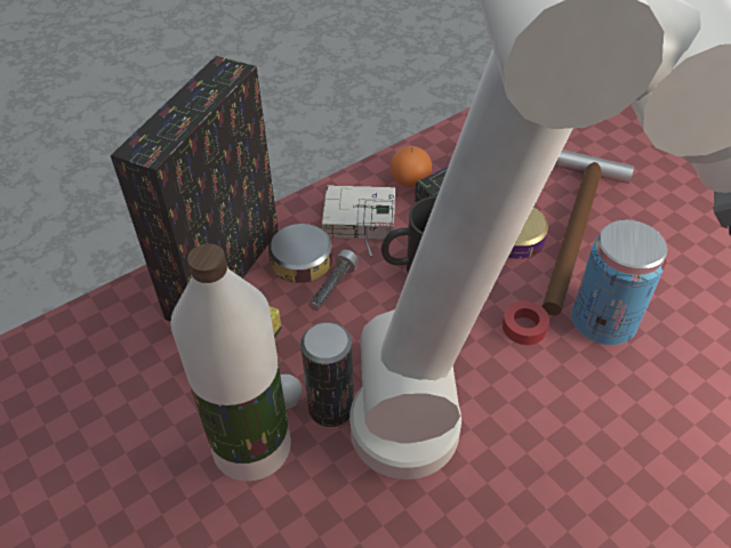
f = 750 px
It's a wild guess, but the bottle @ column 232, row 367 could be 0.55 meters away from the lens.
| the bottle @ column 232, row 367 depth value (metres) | 0.657 |
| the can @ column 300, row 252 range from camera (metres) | 0.994 |
